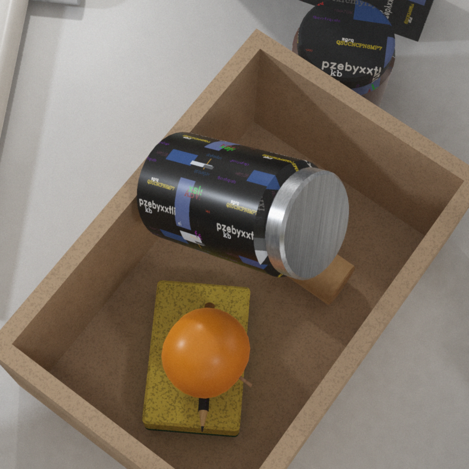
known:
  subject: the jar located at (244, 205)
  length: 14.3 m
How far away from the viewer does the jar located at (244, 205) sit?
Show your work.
14.3 m can't be right, so I'll go by the picture.
Real size ≈ 14.3 cm
Edge pixels: (141, 169), (344, 236)
Size in pixels = √((344 − 141)² + (236 − 169)²) = 214 px
Focal length ≈ 980 px
Distance from the camera = focal length × real size / size in pixels = 980 × 14.3 / 214 = 65.5 cm
